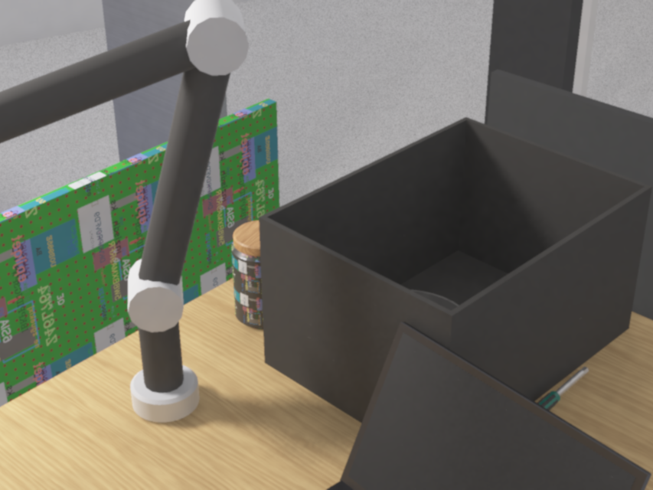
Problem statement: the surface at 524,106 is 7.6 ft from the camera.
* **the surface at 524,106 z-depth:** 7.6 ft
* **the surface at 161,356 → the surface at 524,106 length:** 3.5 ft
